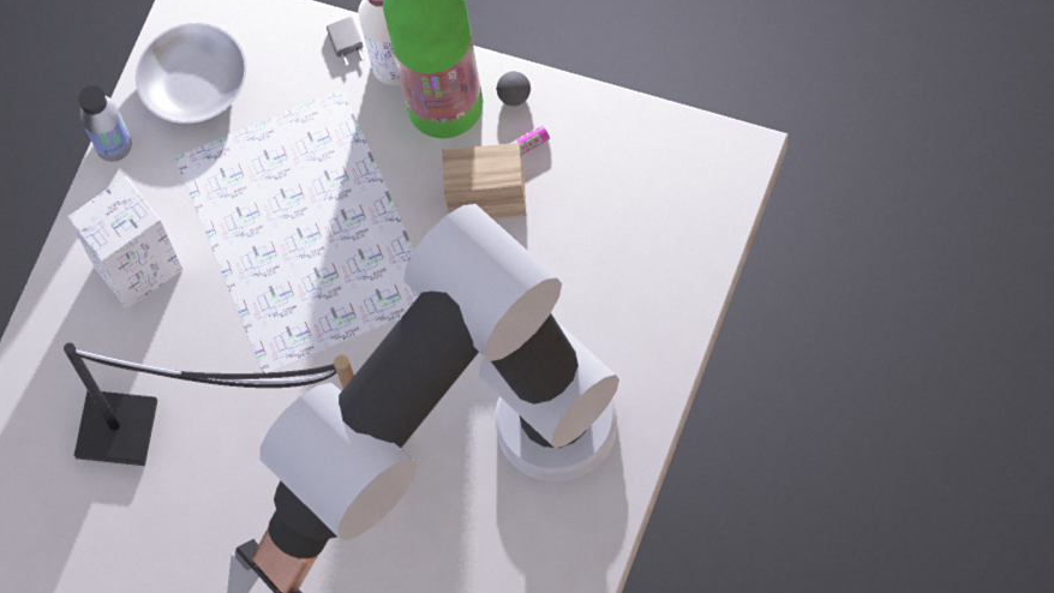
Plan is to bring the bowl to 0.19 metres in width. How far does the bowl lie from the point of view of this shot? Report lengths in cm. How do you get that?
True size ≈ 12.8 cm
Opposite edges: (136, 73), (245, 73)
Apparent size = 245 - 136 = 109 px
Focal length ≈ 2750 px
Depth = focal length * true size / apparent size = 2750 * 12.8 / 109 = 322.9 cm
